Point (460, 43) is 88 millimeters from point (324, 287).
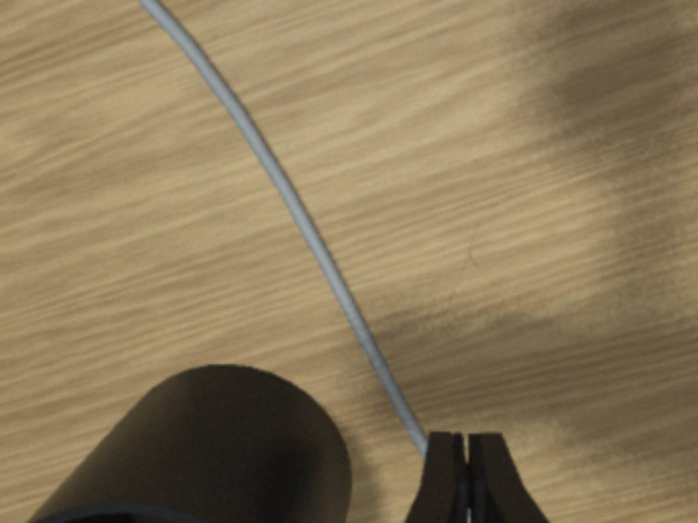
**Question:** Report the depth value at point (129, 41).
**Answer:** Approx. 267 millimeters

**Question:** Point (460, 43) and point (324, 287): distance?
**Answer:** 88 millimeters

